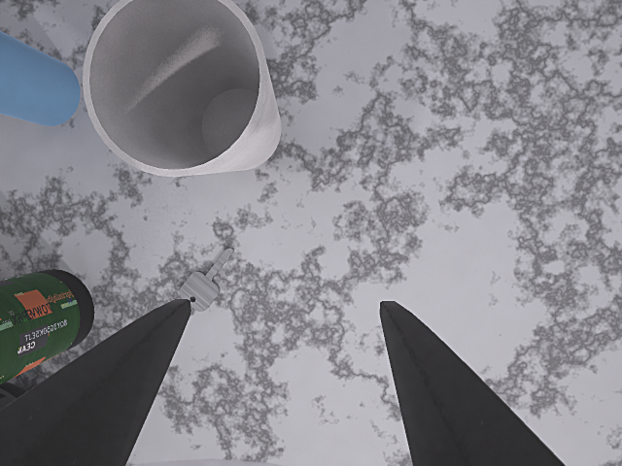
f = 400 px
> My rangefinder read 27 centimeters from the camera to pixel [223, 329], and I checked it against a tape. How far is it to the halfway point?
13.5 centimeters.
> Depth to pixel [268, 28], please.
25.4 centimeters.
